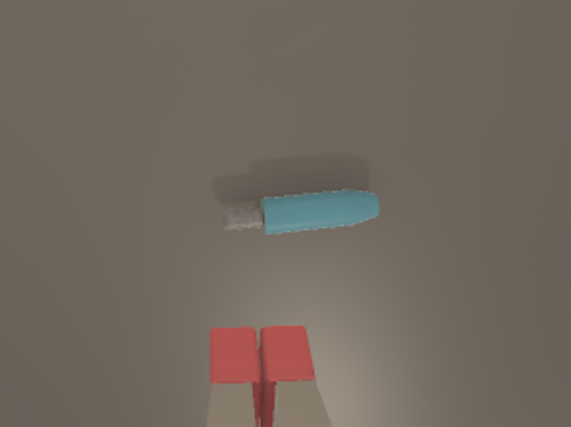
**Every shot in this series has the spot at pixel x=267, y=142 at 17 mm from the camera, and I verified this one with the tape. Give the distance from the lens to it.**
I think there's been a mix-up: it looks like 17.2 centimetres, not 17 mm.

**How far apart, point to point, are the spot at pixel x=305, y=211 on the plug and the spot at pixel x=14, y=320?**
Just about 9.7 centimetres.

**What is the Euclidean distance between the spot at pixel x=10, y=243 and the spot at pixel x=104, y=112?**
It's about 5 centimetres.

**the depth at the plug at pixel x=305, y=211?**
17.5 centimetres from the camera.

